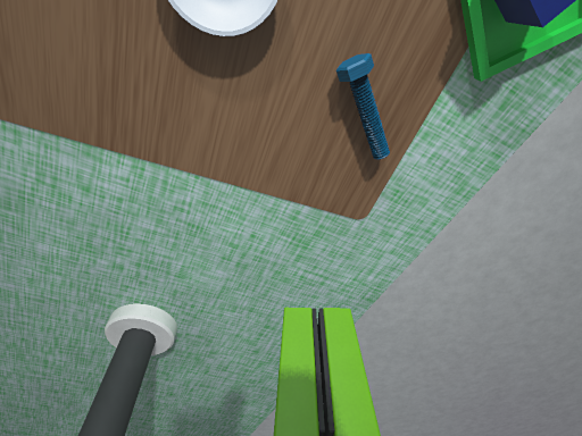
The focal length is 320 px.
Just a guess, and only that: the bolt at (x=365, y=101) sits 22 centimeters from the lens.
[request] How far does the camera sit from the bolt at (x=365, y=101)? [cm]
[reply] The bolt at (x=365, y=101) sits about 26.4 centimeters away.
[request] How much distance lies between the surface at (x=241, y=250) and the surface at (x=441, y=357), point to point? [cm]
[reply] Straight line: 212.9 centimeters.
